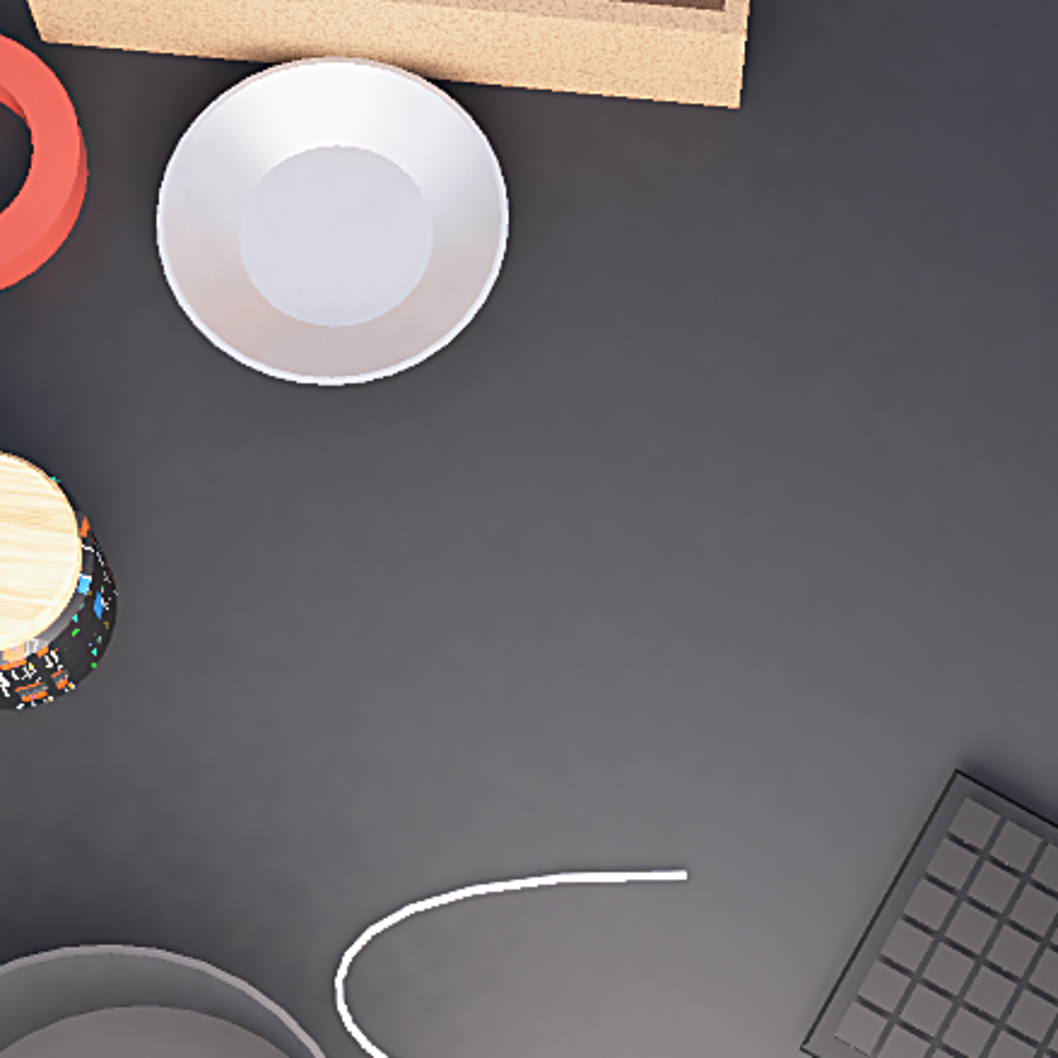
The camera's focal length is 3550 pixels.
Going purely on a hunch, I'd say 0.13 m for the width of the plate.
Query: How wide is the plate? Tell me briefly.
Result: About 0.14 m.
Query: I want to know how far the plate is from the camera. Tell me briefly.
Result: 1.5 m or so.
